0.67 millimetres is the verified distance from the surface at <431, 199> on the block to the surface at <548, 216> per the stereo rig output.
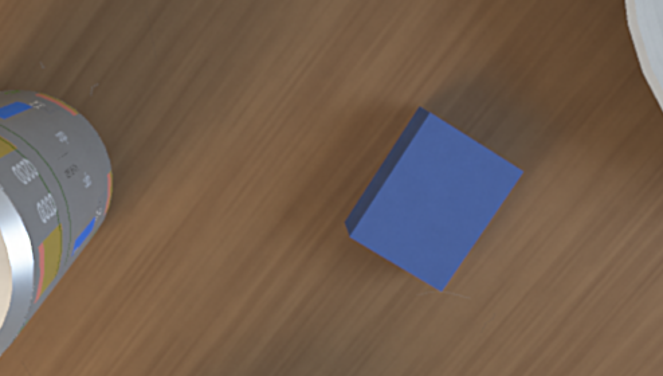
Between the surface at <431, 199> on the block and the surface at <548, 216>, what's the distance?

About 56 millimetres, going by the photo. Is 0.67 millimetres a typo?

